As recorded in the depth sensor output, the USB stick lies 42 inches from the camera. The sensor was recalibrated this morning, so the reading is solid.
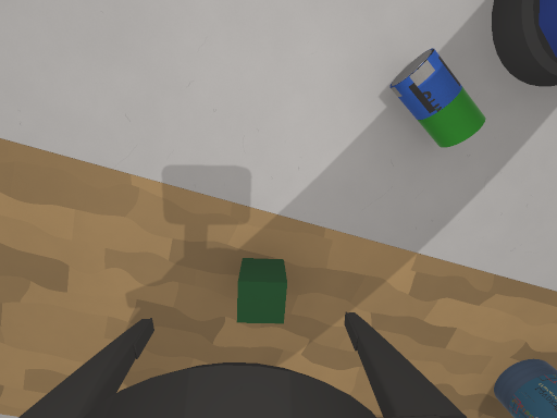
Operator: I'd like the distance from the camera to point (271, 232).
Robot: 6.8 inches.
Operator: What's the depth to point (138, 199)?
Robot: 6.4 inches.
